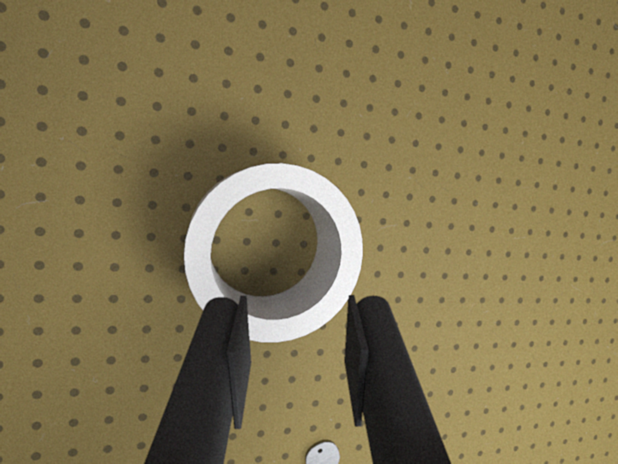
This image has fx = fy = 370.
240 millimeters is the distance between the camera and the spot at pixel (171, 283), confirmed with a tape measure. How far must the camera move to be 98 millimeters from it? 142 millimeters
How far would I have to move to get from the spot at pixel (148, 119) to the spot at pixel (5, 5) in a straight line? About 87 millimeters
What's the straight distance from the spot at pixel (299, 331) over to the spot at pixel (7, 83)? About 211 millimeters
